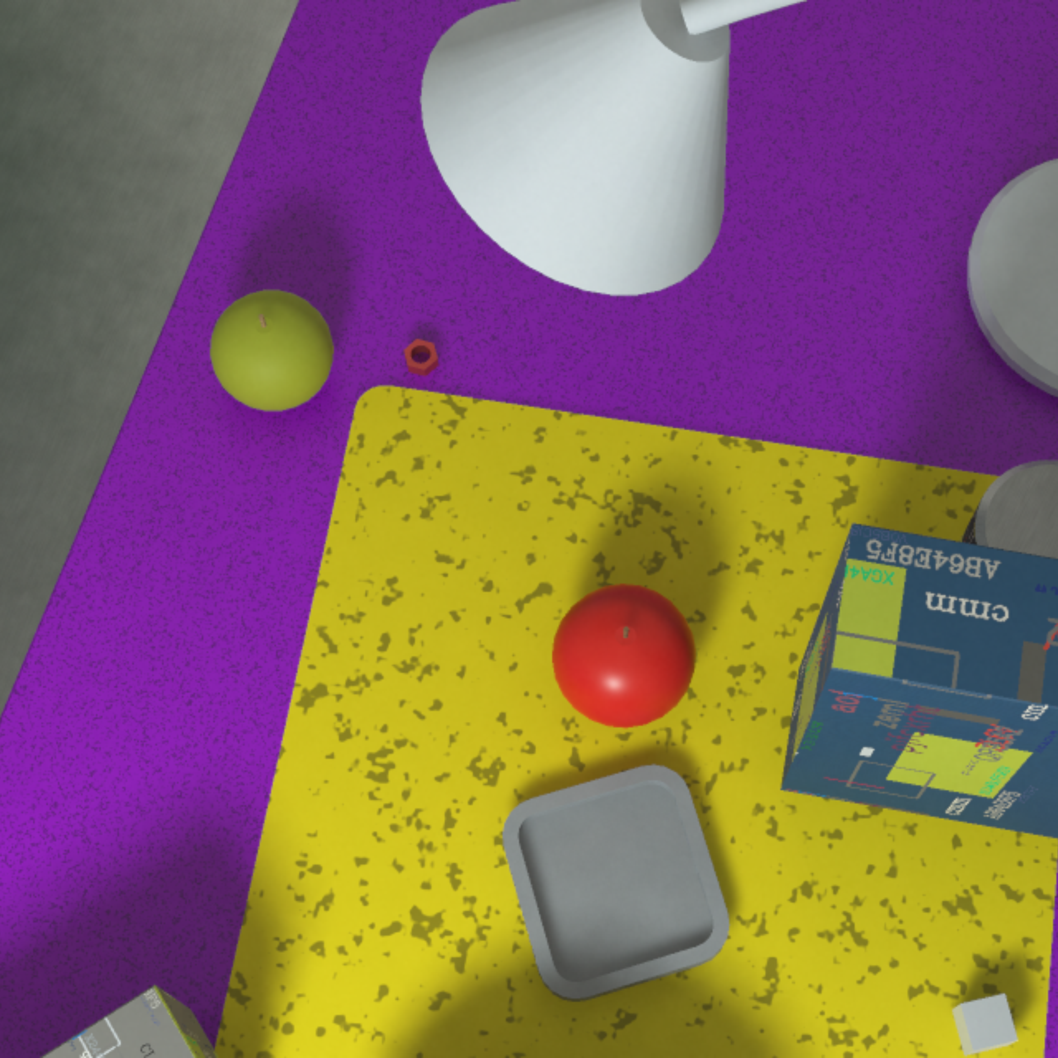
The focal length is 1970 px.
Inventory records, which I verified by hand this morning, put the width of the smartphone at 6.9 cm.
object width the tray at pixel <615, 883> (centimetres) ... 9.2
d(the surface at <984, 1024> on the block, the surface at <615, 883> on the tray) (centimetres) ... 18.4
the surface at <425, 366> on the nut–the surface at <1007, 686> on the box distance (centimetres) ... 39.4
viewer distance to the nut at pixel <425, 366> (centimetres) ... 102.7
